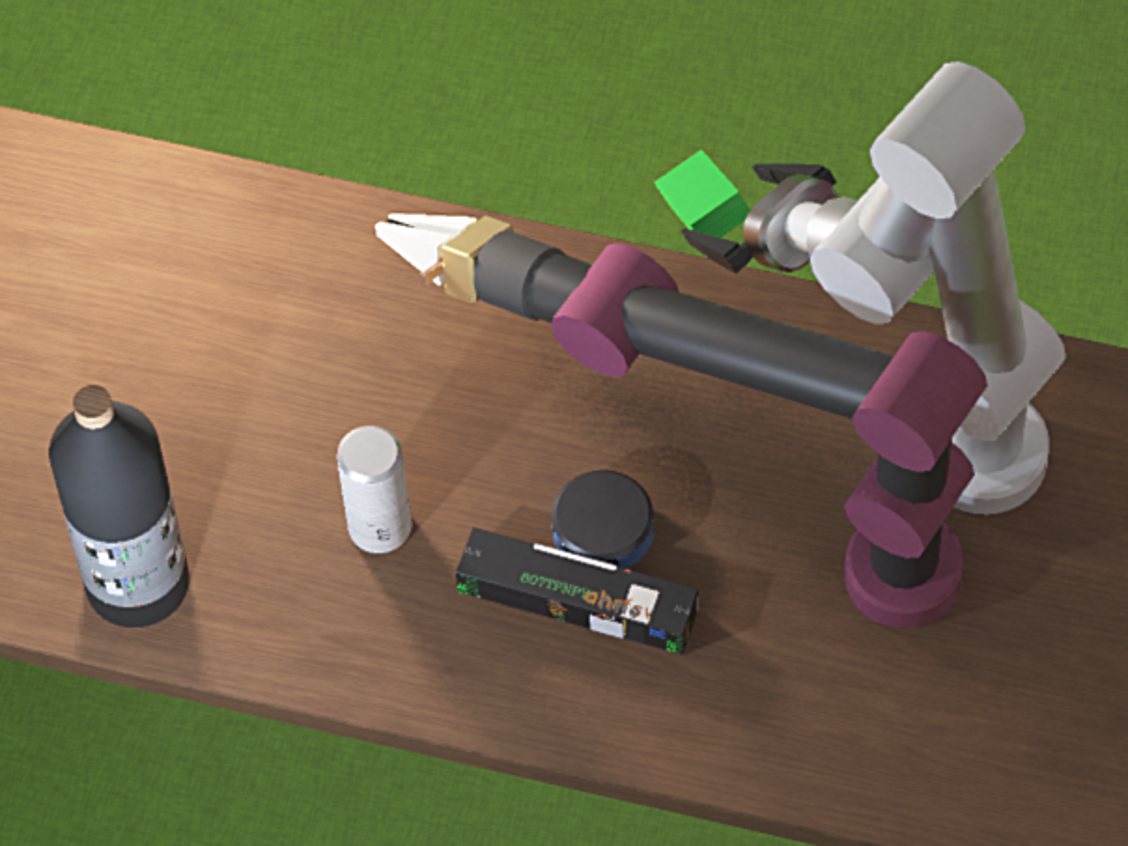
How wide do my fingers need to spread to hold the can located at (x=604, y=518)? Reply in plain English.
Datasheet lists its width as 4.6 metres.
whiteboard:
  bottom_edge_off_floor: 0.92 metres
It looks closer to 0.08 metres, so I'd double-check that 4.6 metres.
